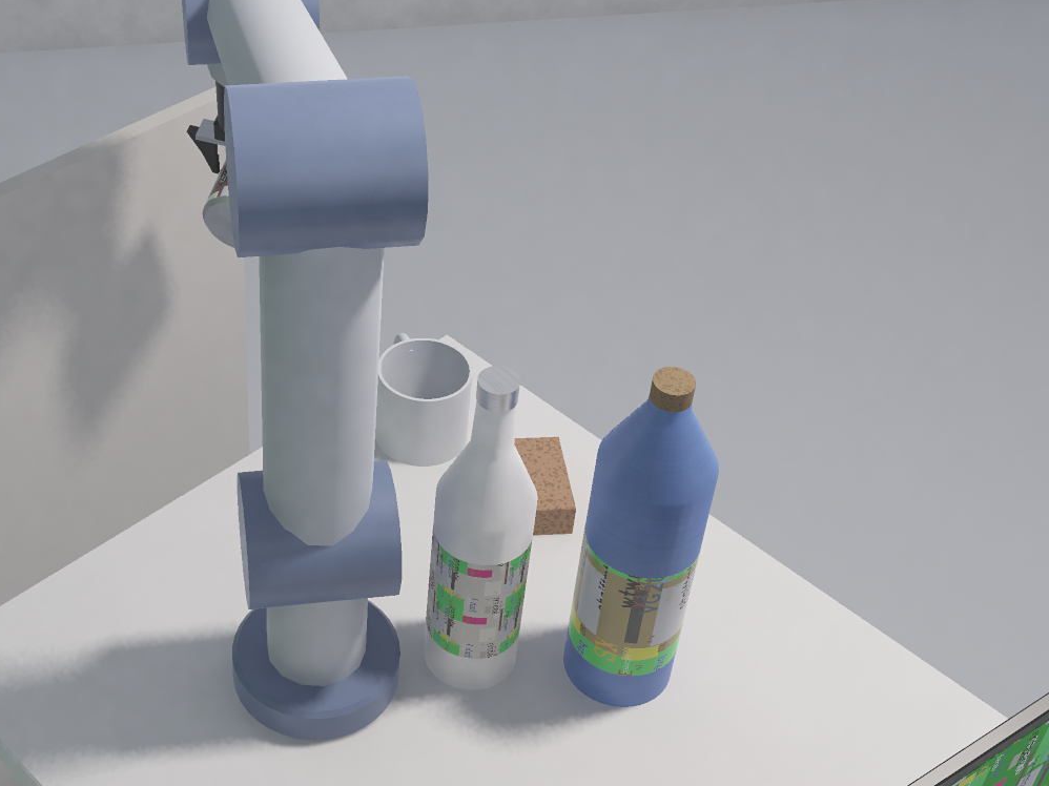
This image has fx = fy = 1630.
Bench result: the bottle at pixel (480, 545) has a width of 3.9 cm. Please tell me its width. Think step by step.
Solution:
Actual size ≈ 3.9 cm (from the question)
There's nothing to calculate: the width is 3.9 cm.
